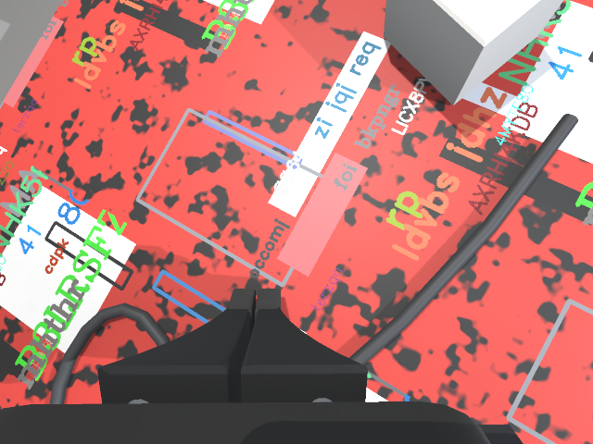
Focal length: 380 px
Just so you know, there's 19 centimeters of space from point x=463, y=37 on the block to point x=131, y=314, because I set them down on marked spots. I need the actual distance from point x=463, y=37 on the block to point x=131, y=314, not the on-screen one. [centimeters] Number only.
19
